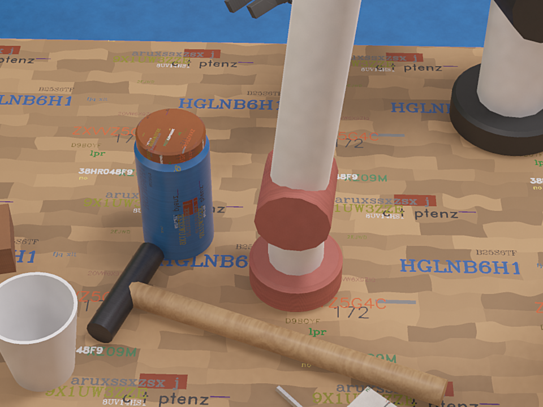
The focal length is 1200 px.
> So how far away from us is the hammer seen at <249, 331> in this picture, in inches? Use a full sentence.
The distance between the lens and the hammer seen at <249, 331> is 43.2 inches.
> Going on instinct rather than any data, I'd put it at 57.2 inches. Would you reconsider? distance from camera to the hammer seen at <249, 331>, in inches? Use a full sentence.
The camera is separated from the hammer seen at <249, 331> by 43.2 inches.
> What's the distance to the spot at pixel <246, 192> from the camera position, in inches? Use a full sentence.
The spot at pixel <246, 192> has a depth from the camera of 49.5 inches.
